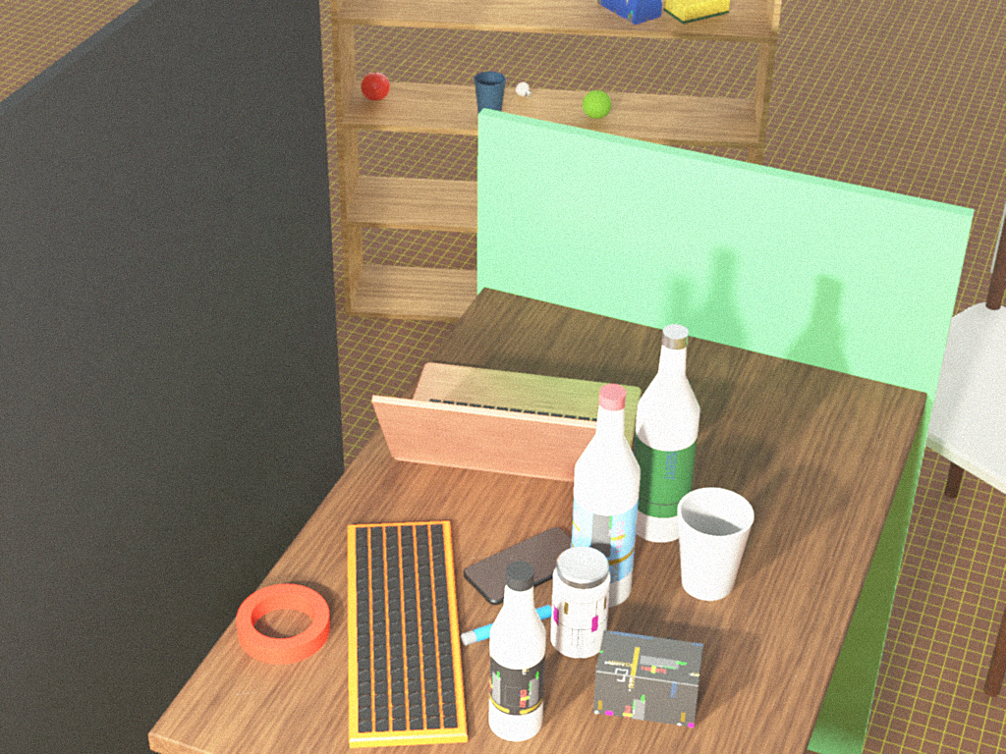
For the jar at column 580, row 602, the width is 0.06 m.
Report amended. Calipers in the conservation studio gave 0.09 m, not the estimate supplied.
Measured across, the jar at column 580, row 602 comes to 0.09 m.
